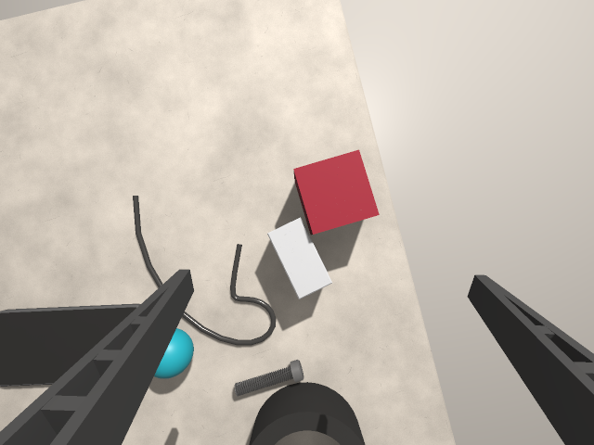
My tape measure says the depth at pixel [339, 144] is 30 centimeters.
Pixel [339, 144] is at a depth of 30 centimeters.
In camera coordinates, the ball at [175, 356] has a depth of 25 centimeters.
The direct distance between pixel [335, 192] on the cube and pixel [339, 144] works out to 8 centimeters.
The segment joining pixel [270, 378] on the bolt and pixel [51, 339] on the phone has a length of 22 centimeters.
